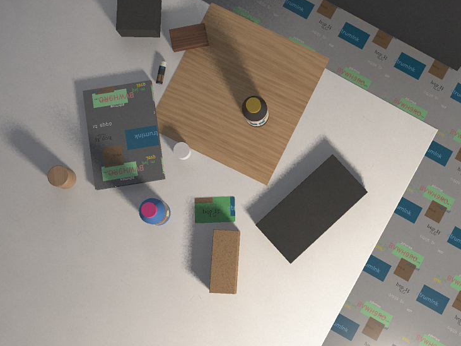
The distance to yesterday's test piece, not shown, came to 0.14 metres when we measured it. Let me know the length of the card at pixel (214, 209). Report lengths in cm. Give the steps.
Depth ≈ 190.0 cm
Edge pixels: (195, 210), (235, 209)
Size in pixels = √((235 - 195)² + (210 - 209)²) = 40 px
Focal length ≈ 890 px
Physical size = depth · size in pixels / focal length = 190.0 · 40 / 890 = 8.5 cm
